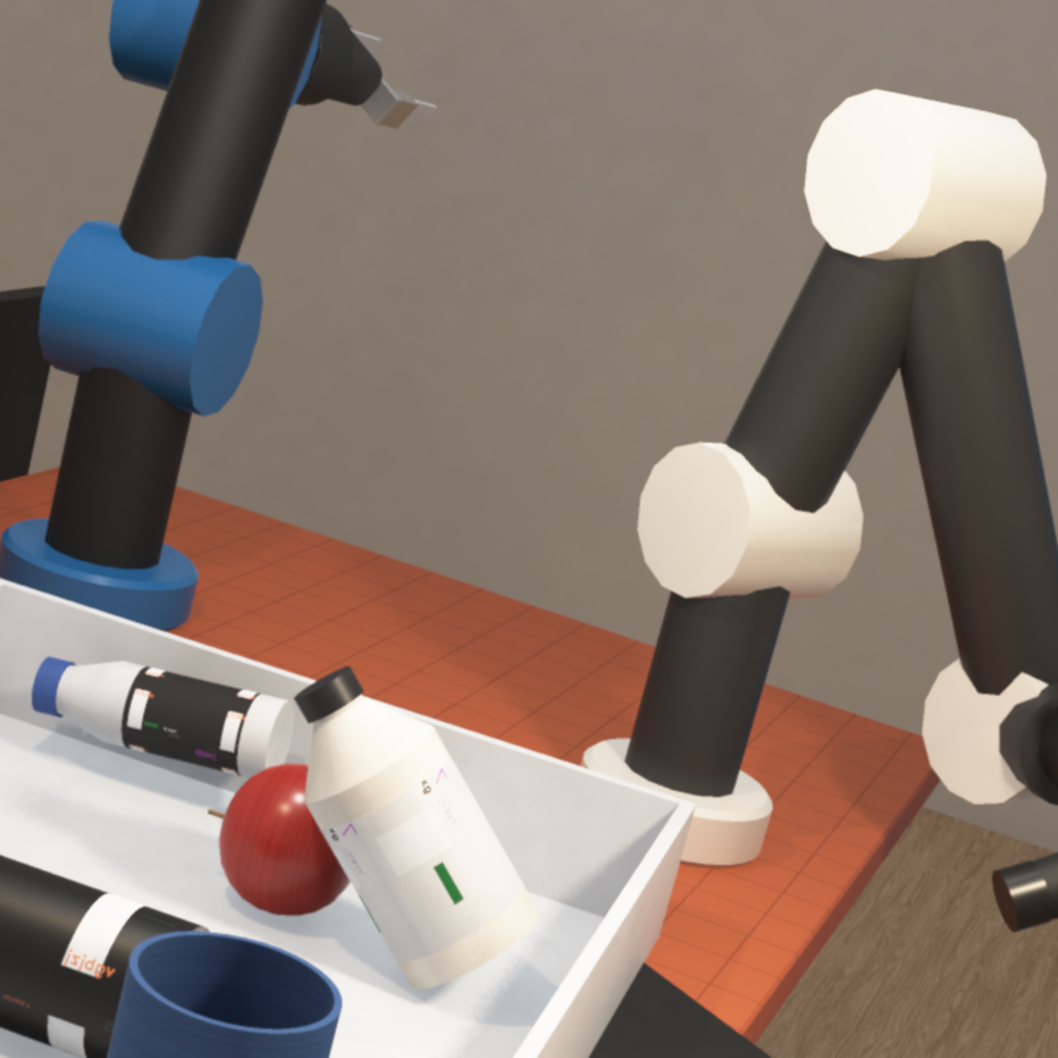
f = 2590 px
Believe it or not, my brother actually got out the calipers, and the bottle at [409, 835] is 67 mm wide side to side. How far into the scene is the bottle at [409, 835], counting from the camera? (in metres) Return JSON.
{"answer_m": 1.168}

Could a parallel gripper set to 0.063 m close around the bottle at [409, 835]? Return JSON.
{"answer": false}

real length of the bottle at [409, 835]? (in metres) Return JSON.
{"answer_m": 0.149}

